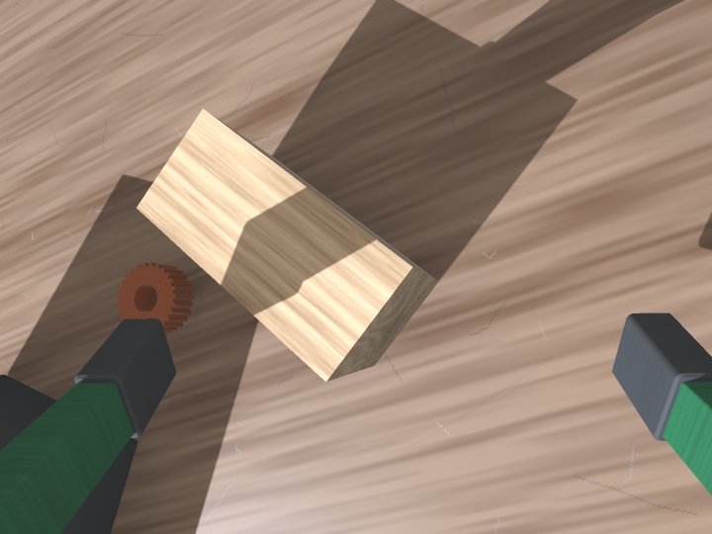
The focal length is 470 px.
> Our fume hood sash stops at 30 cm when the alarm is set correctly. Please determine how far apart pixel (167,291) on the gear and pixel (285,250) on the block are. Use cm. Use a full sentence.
Going straight from pixel (167,291) on the gear to pixel (285,250) on the block covers 6.8 centimetres.
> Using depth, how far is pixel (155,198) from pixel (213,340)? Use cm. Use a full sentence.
The segment joining pixel (155,198) and pixel (213,340) has a length of 5.8 centimetres.
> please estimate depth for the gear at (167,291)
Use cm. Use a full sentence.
The z-distance from the camera to the gear at (167,291) is 16.2 centimetres.
